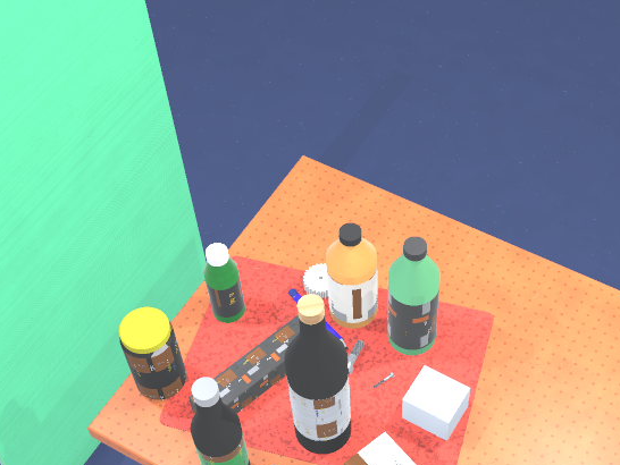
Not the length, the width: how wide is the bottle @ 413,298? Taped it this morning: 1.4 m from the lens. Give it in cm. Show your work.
Depth ≈ 140.0 cm (from the question)
Edge pixels: (388, 295), (438, 295)
Apparent size = 438 - 388 = 50 px
Focal length ≈ 1080 px
True size = depth · apparent size / focal length = 140.0 · 50 / 1080 = 6.5 cm
